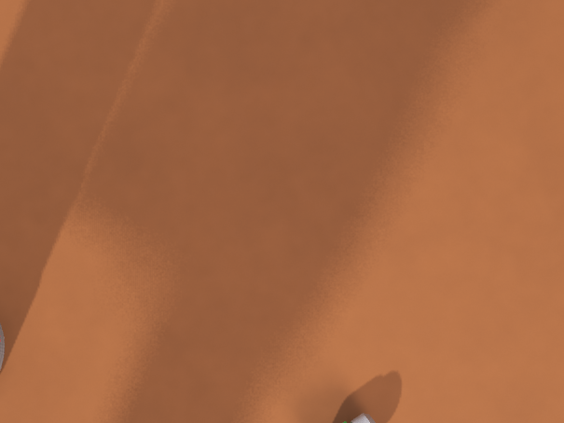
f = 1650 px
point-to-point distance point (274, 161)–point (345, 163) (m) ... 0.046
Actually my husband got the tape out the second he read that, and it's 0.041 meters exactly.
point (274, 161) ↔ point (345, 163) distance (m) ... 0.041
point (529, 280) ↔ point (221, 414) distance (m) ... 0.187
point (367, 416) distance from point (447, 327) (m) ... 0.07
